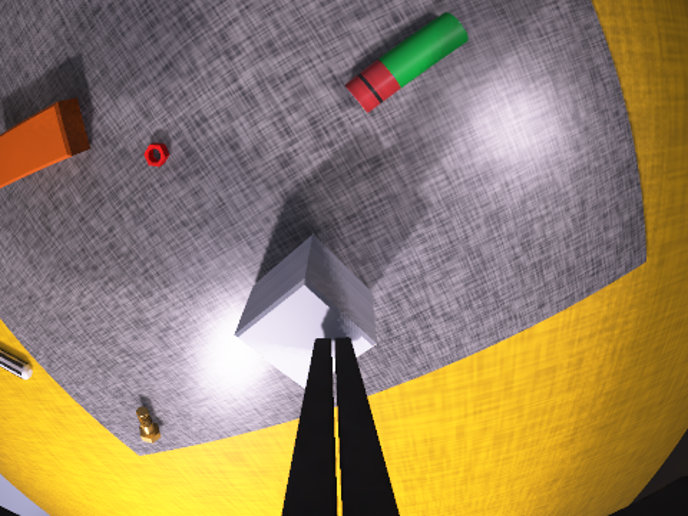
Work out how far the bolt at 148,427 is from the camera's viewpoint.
22.4 centimeters
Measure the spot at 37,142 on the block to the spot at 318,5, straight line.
14 centimeters
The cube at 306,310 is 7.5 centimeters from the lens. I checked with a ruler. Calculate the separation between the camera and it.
7.5 centimeters
